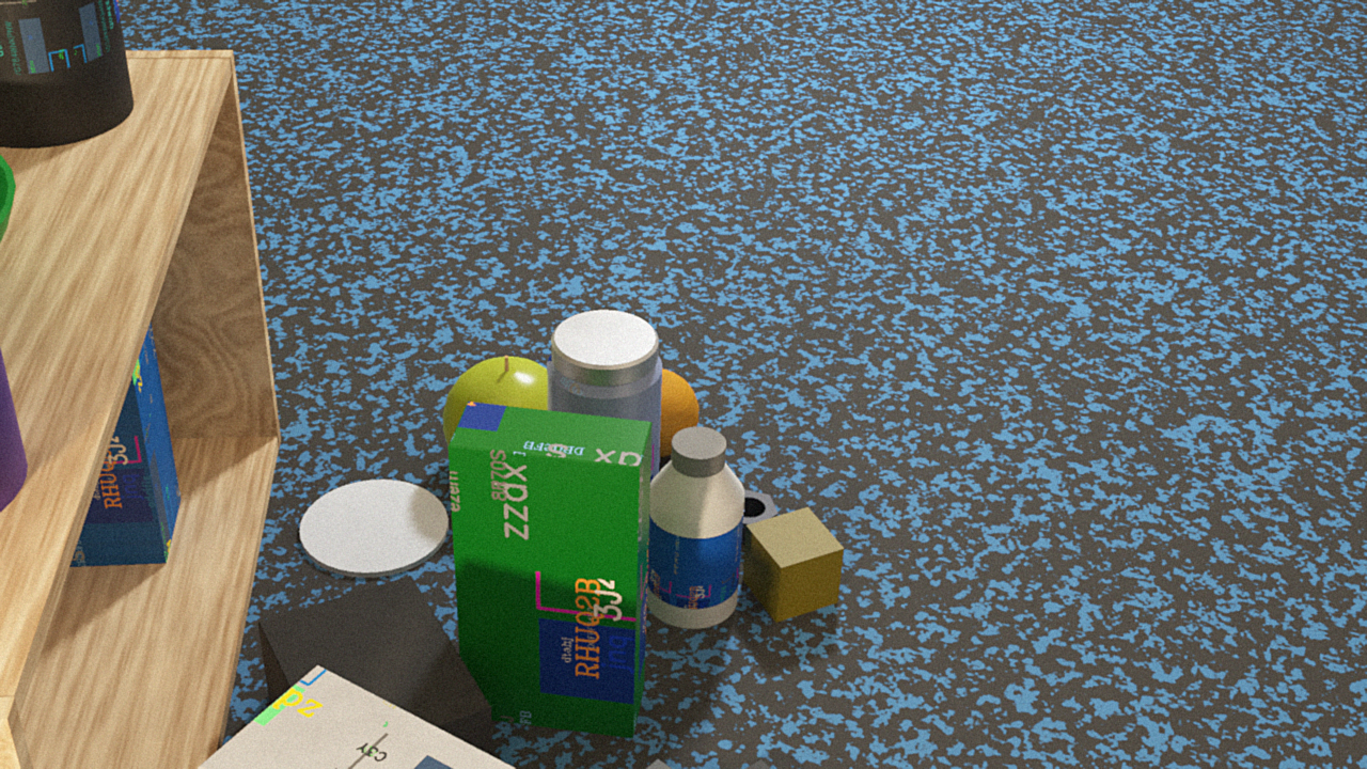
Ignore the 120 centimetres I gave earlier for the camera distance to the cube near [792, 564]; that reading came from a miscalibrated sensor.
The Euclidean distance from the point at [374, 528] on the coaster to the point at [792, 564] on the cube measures 26.1 centimetres.
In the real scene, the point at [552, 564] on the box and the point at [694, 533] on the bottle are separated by 11.8 centimetres, point to point.
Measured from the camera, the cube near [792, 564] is 95.1 centimetres away.
